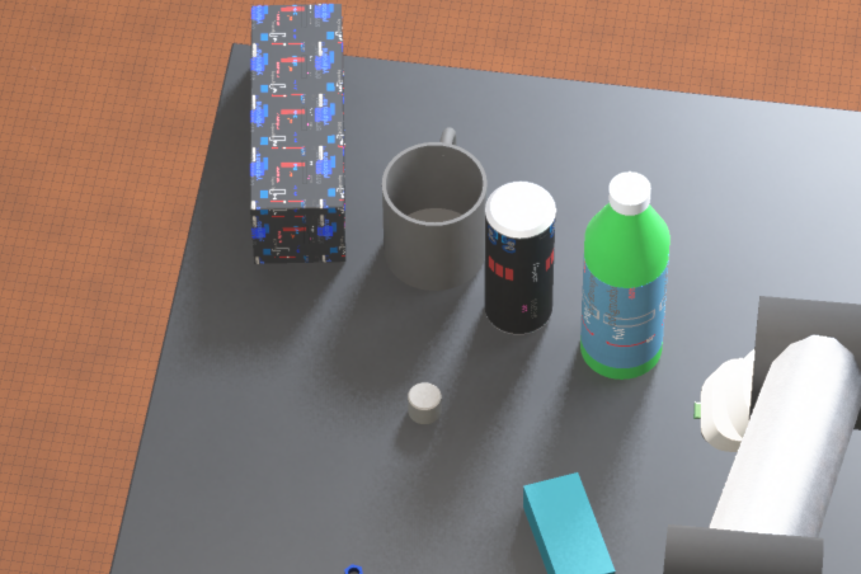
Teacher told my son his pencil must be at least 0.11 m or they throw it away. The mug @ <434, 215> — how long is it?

0.12 m.

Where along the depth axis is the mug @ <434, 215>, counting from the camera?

3.16 m.

